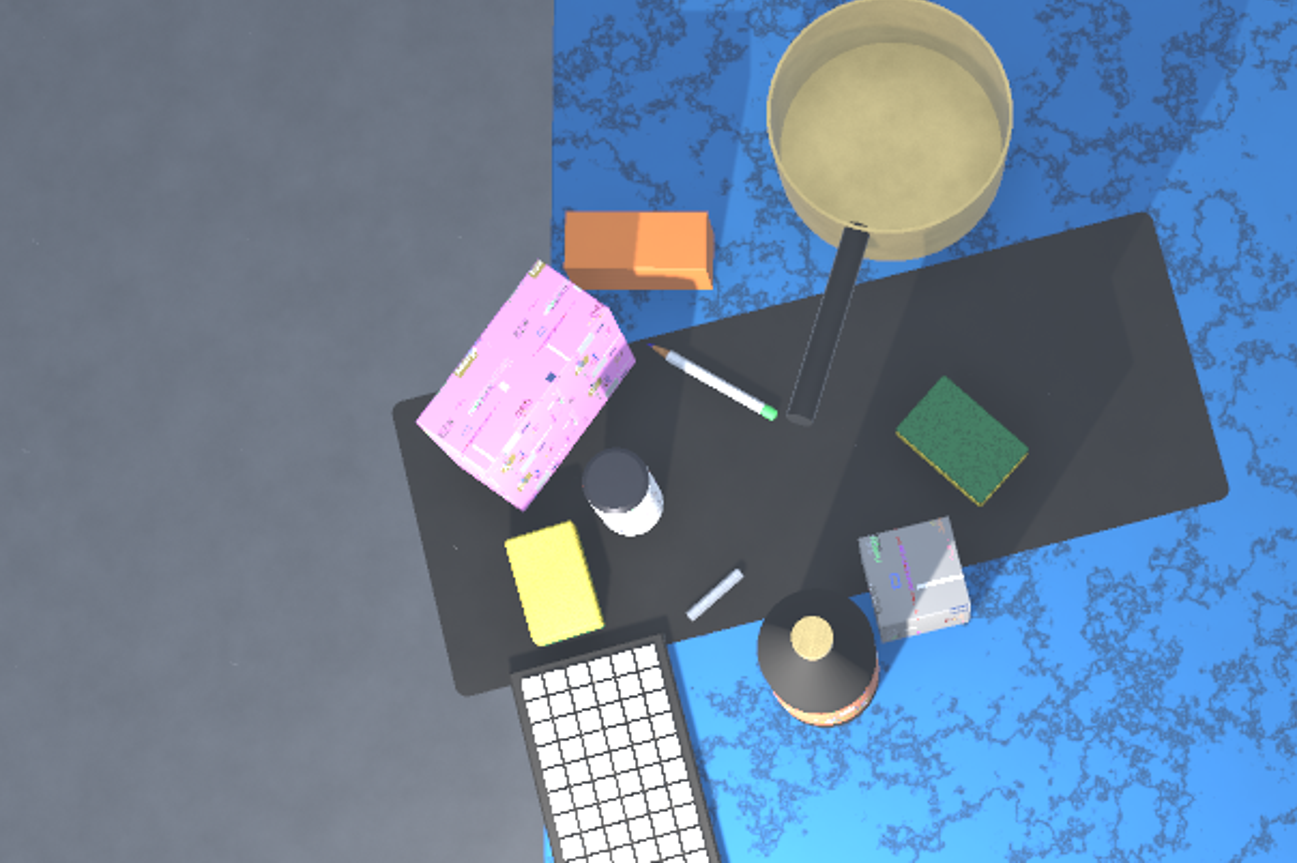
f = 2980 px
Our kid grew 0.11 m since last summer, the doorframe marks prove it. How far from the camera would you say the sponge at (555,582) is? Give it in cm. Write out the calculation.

Actual size ~ 8.9 cm
Edges: (539, 531), (570, 636)
Size in pixels = sqrt((570 - 539)**2 + (636 - 531)**2) = 109 px
Depth = focal length * actual size / size in pixels = 2980 * 8.9 / 109 = 243.3 cm
